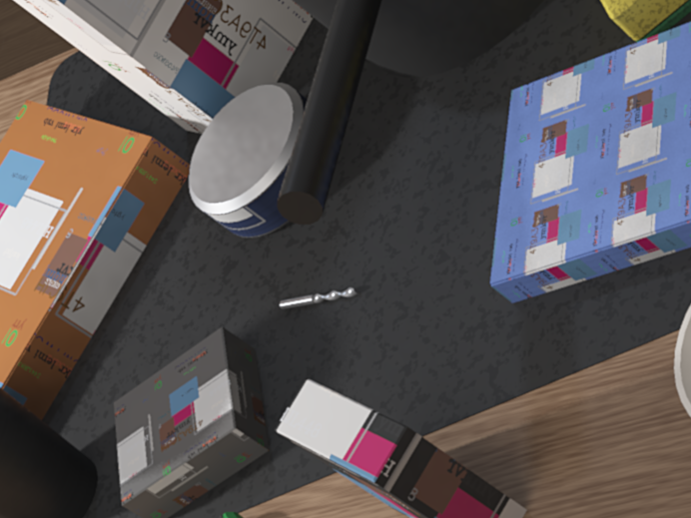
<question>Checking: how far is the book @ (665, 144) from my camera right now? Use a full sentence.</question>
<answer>Along the camera's viewing axis, the book @ (665, 144) is 106.4 centimeters out.</answer>
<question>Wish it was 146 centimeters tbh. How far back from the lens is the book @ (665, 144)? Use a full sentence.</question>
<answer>The depth at the book @ (665, 144) is 106.4 centimeters.</answer>
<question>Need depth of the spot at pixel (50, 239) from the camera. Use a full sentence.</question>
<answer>Seen from the camera, the spot at pixel (50, 239) lies at a depth of 134.8 centimeters.</answer>
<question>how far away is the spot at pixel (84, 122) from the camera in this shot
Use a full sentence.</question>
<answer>The spot at pixel (84, 122) sits 138.9 centimeters from the camera.</answer>
